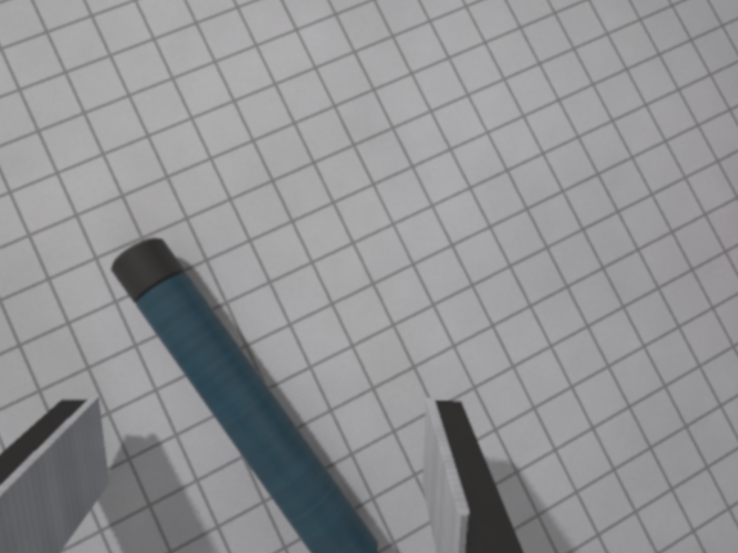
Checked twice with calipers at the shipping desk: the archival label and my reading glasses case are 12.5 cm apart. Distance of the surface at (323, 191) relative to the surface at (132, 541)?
Close to 10.3 cm.
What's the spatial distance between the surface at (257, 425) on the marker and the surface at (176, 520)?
roughly 3.6 cm
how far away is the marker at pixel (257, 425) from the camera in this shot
The depth is 12 cm.
